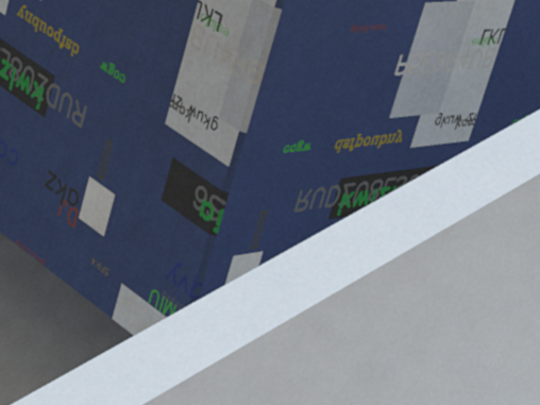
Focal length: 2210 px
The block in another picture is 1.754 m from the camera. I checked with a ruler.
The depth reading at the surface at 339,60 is 0.315 m.
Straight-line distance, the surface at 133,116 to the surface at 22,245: 0.034 m.
